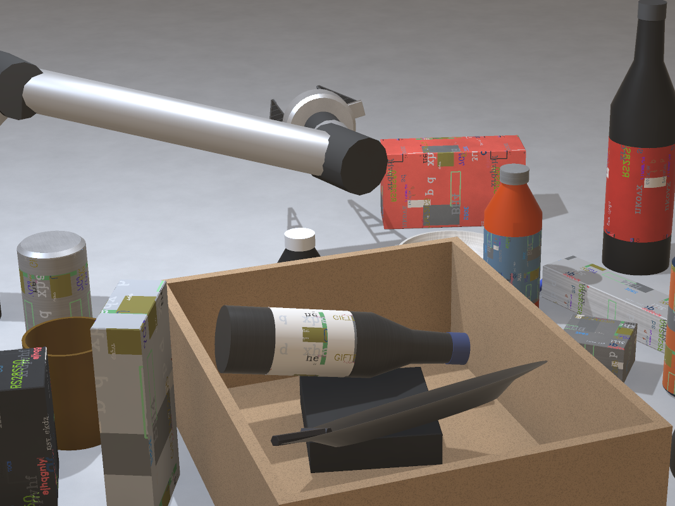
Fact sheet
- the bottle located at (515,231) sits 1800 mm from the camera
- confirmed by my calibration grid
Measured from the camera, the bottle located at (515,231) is 1800 mm away.
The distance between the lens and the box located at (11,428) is 1413 mm.
